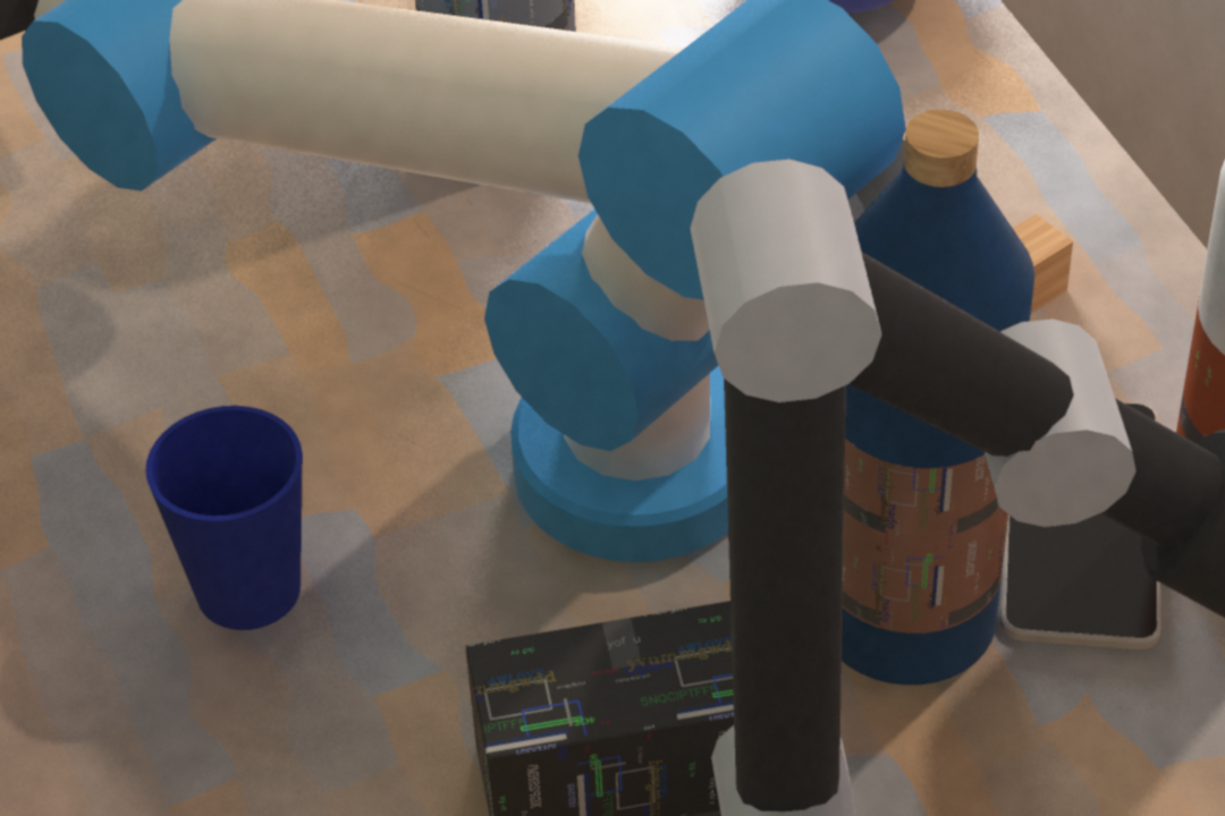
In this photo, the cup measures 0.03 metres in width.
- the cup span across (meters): 0.03
